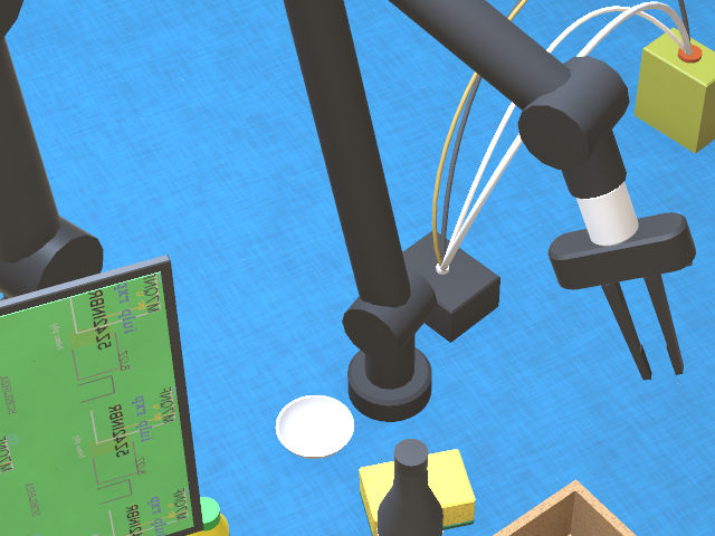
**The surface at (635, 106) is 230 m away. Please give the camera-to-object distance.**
It looks closer to 228 centimetres, so I'd double-check that 230 m.

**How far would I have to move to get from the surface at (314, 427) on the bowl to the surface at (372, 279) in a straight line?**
20 centimetres

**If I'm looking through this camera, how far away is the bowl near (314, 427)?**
195 centimetres

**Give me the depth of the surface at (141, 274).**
144 centimetres

